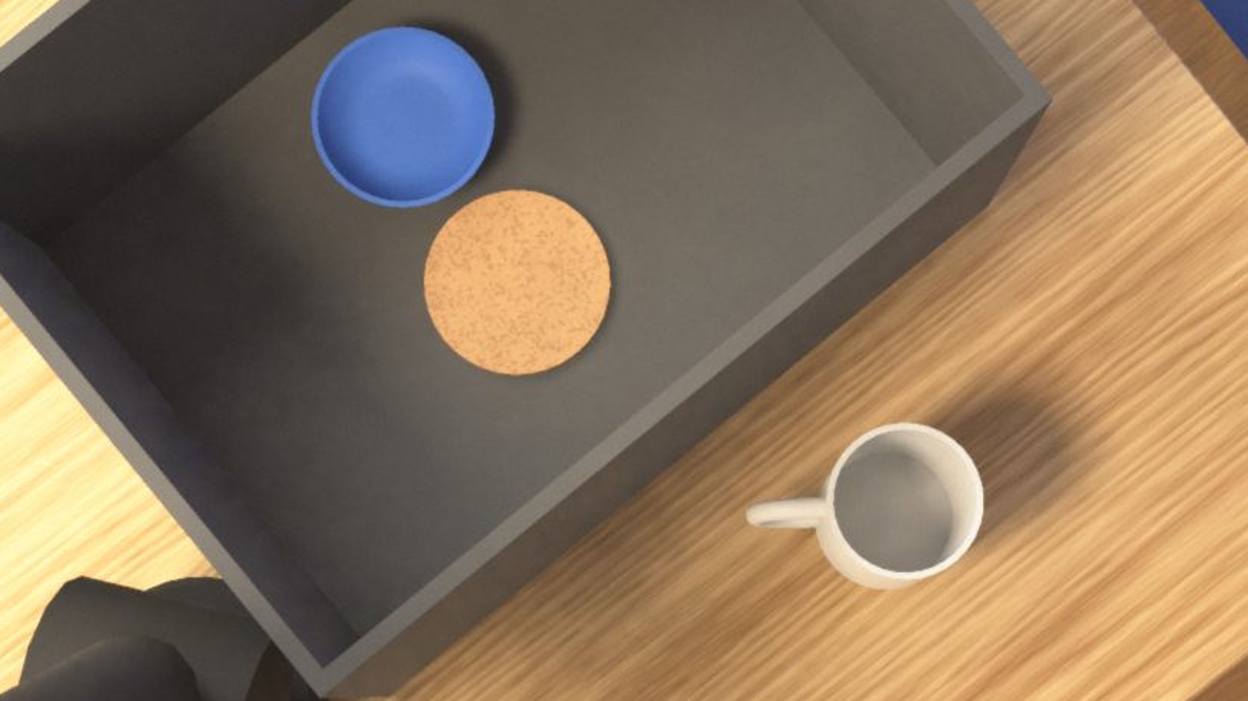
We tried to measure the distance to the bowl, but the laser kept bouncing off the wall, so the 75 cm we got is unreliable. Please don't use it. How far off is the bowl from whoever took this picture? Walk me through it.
Physical size: about 9.2 cm
Endpoints: (311, 117), (493, 117)
Apparent size = 493 - 311 = 182 px
Focal length: about 1810 px
Depth = focal length * physical size / apparent size = 1810 * 9.2 / 182 = 91.5 cm
